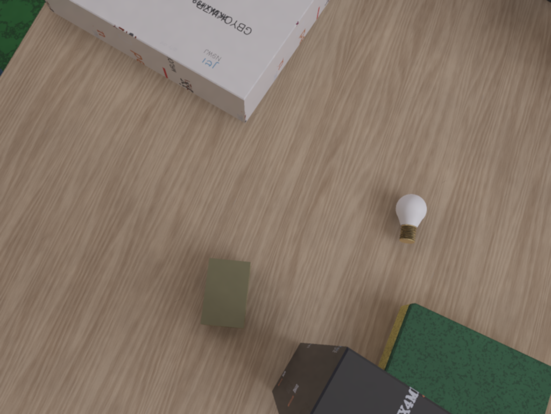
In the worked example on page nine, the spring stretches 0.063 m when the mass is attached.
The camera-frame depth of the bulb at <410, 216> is 0.36 m.
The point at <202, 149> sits 0.39 m from the camera.
